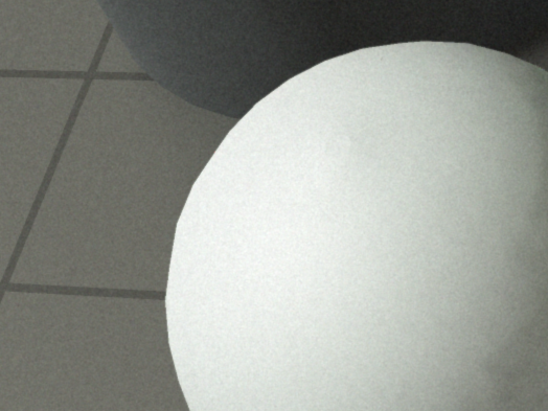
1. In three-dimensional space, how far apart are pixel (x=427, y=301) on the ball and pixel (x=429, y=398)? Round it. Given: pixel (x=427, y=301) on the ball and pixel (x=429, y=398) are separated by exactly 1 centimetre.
The stated value is 1 centimetre.
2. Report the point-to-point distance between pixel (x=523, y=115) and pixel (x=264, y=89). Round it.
It comes to 8 centimetres.
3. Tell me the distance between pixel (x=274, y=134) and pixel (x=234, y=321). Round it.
2 centimetres
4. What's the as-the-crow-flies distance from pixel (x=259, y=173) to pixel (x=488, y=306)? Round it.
Straight line: 3 centimetres.
